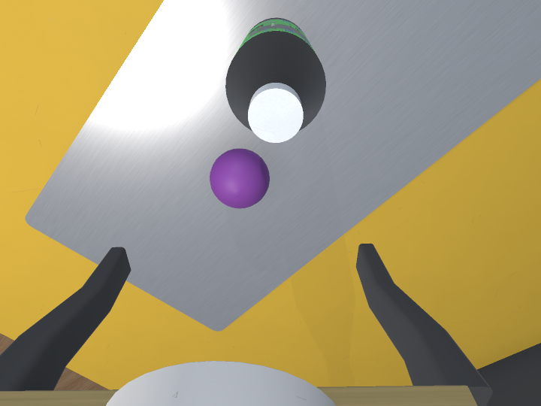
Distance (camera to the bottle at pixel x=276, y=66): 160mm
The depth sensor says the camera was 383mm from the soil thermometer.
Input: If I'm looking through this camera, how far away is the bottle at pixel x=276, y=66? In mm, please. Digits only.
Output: 160
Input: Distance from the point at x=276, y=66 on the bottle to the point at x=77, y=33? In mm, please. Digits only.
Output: 198
